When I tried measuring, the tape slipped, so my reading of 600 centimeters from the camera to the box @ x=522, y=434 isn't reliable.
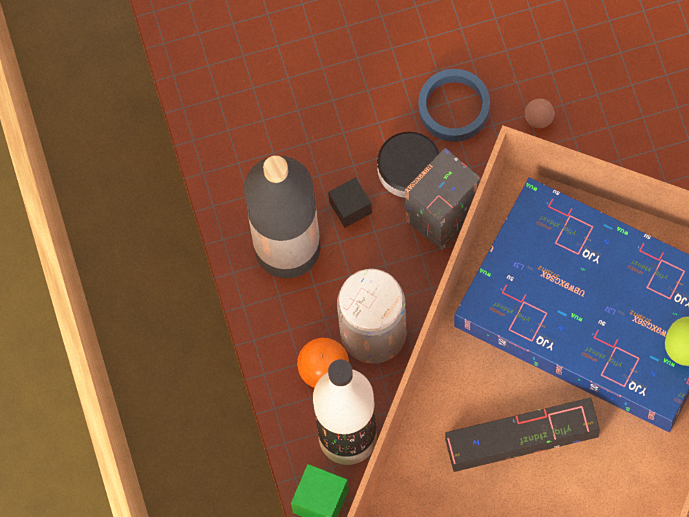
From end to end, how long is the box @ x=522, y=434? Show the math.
Depth: about 436.5 cm
Opposite edges: (448, 452), (596, 417)
Size in pixels = sqrt((596 - 448)^2 + (452 - 417)^2) = 152 px
Focal length: about 3370 px
Physical size = depth * size in pixels / focal length = 436.5 * 152 / 3370 = 19.7 cm
